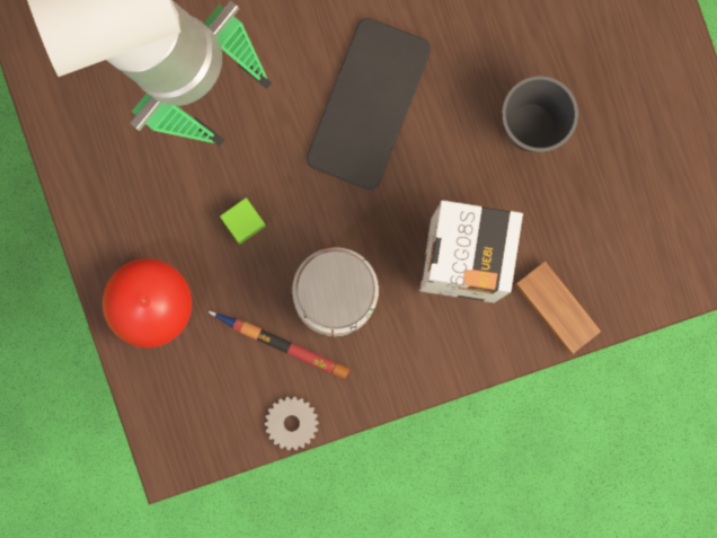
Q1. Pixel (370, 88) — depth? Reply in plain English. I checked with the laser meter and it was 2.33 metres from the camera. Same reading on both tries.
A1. The camera sees pixel (370, 88) at a depth of 2.33 metres.

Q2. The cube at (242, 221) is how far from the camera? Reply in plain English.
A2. The depth of the cube at (242, 221) is 2.3 metres.

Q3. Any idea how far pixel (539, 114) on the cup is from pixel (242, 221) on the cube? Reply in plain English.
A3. Straight-line distance, pixel (539, 114) on the cup to pixel (242, 221) on the cube: 0.3 metres.

